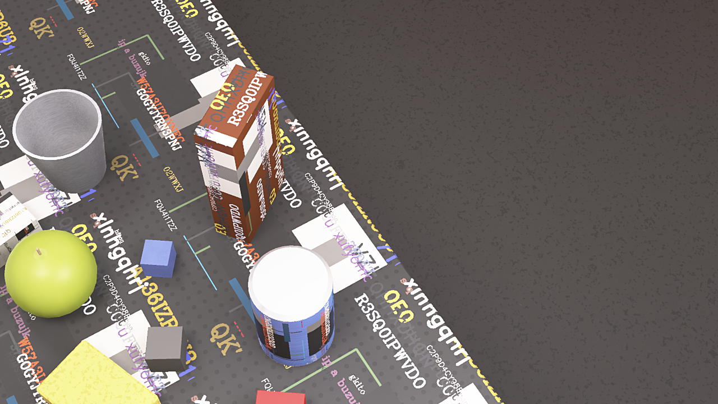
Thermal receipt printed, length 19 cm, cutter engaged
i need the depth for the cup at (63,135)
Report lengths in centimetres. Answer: 100.6 centimeters
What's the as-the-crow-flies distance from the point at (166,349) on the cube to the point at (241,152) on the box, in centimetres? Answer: 19.5 centimeters
